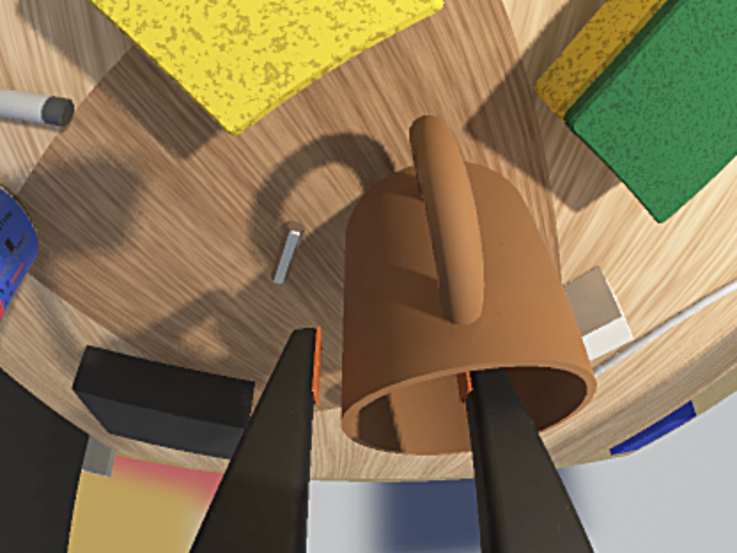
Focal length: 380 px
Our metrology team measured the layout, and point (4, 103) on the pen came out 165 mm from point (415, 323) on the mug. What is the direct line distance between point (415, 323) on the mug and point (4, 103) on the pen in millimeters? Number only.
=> 165
